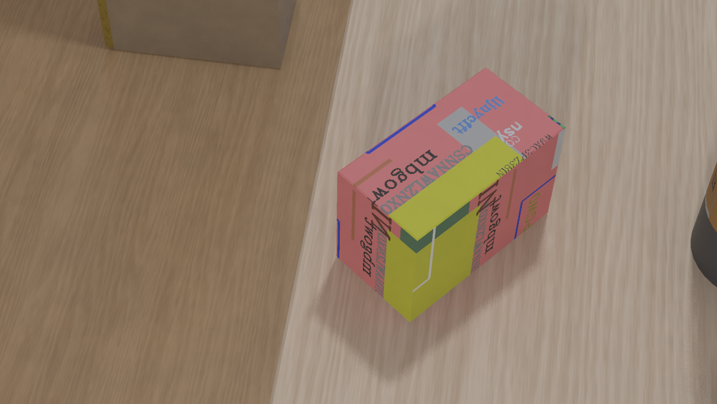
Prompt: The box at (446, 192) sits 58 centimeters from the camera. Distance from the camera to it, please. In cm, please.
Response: 58 centimeters, as you mentioned.

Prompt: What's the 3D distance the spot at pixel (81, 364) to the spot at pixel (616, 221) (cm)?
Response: Straight line: 88 centimeters.

